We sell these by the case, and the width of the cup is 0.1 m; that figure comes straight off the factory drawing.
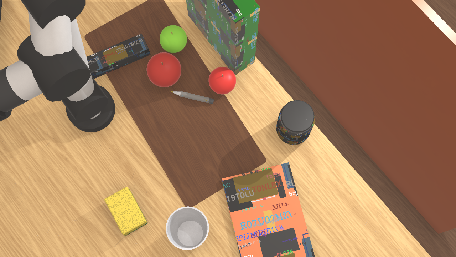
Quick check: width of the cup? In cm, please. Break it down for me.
Real span = 10.0 cm (given)
No estimate is needed, so the answer is 10.0 cm.
